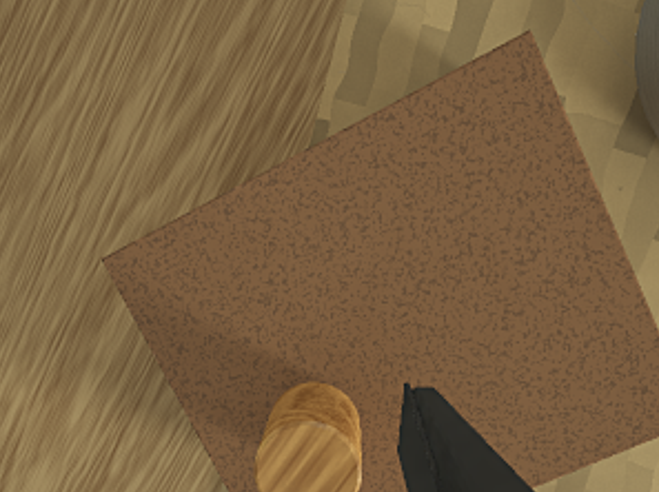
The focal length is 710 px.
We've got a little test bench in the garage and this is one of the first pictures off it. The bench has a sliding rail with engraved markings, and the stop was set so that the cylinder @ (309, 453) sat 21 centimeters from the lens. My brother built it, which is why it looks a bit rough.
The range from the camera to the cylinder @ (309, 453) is 21 centimeters.
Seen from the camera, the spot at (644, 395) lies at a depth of 25 centimeters.
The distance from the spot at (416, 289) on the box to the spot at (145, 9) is 20 centimeters.
